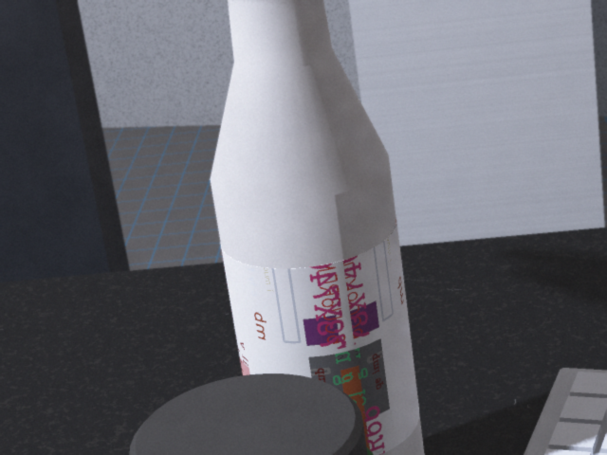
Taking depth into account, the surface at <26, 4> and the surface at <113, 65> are 147.7 centimetres apart.
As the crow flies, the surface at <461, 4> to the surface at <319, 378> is 121.3 centimetres.
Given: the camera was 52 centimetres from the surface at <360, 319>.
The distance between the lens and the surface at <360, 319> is 52 centimetres.
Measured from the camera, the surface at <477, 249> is 77.7 centimetres away.
